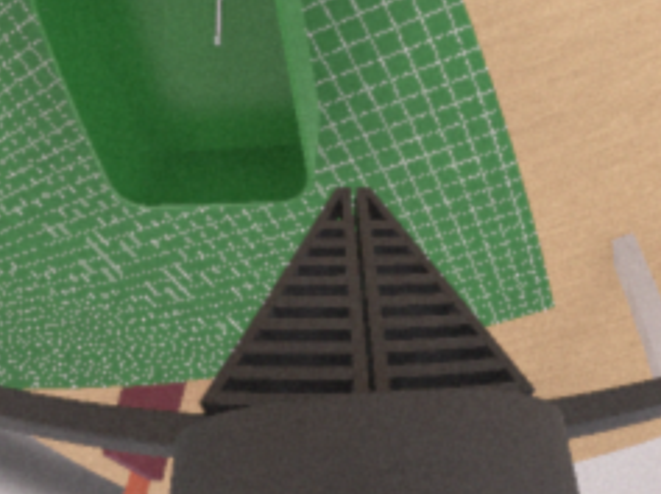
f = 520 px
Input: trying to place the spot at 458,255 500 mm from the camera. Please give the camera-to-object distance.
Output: 493 mm
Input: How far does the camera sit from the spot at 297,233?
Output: 480 mm
